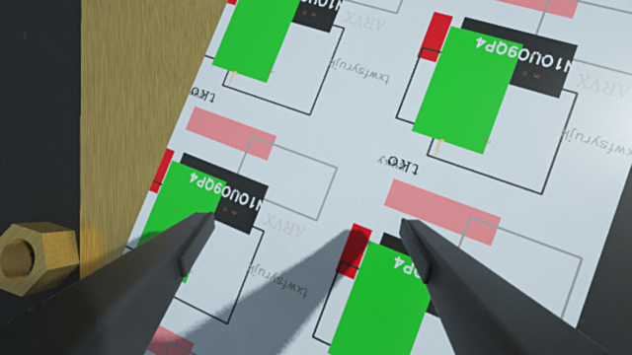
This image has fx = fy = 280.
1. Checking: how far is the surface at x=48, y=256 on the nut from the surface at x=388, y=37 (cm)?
Around 20.3 cm
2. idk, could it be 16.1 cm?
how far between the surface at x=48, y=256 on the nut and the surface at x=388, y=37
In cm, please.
Around 20.3 cm
